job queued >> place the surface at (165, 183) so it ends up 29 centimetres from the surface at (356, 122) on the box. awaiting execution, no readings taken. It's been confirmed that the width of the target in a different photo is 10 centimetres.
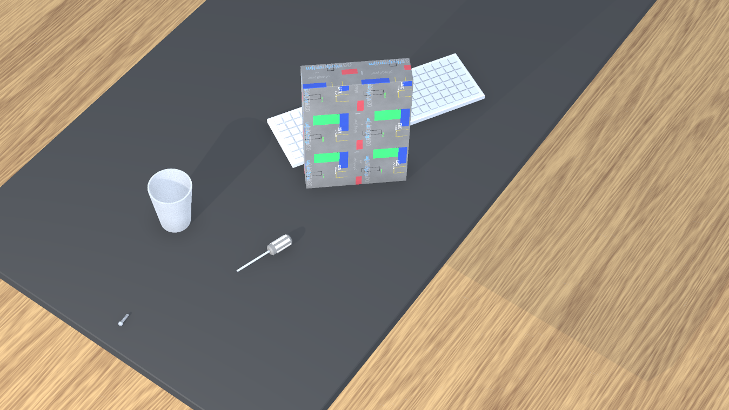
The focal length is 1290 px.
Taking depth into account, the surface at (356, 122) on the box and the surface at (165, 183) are 38 centimetres apart.
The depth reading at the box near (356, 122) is 239 centimetres.
